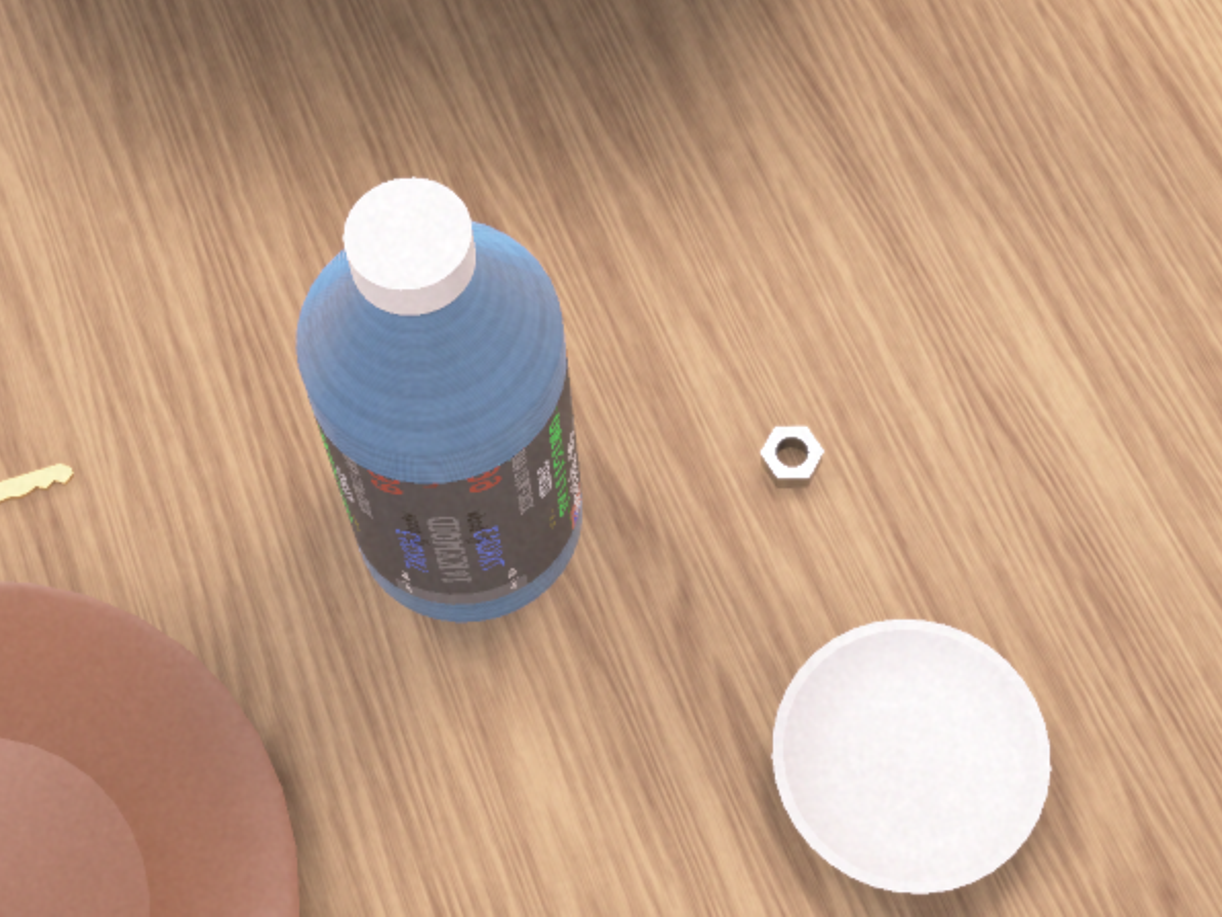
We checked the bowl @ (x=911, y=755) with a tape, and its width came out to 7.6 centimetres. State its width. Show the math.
True span ≈ 7.6 cm (given)
There's nothing to calculate: the width is 7.6 cm.
